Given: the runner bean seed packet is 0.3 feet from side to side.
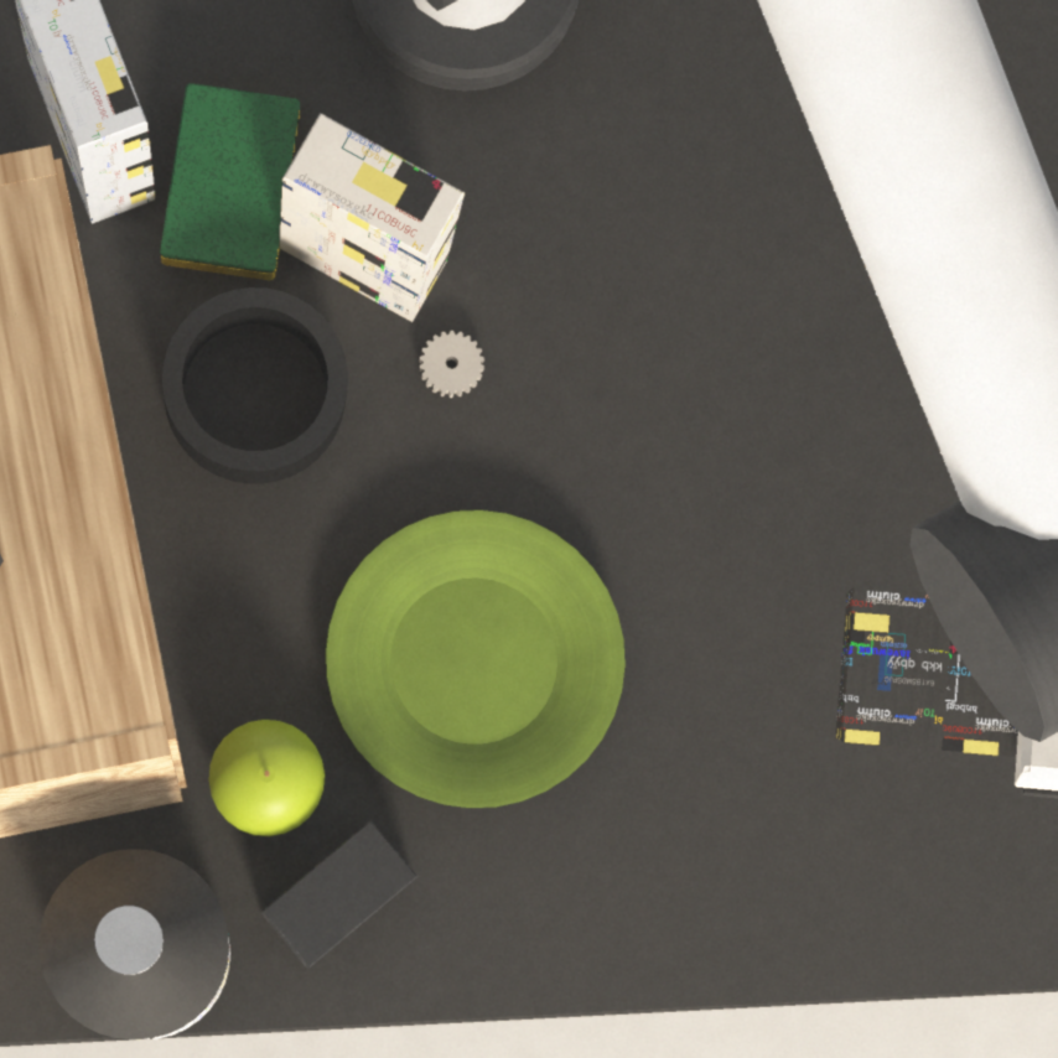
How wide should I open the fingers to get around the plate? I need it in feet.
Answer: ~0.5 feet.
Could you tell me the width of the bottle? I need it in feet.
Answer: ~0.3 feet.
